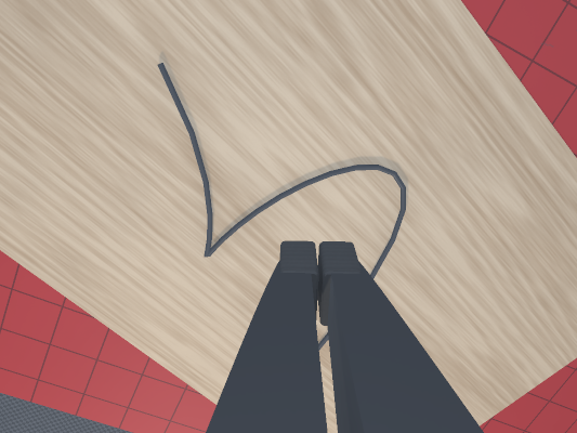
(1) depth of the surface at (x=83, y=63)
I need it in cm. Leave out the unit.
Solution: 19
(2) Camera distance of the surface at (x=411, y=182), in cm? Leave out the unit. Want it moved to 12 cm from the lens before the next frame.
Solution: 21.8
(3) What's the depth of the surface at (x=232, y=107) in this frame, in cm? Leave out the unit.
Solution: 20
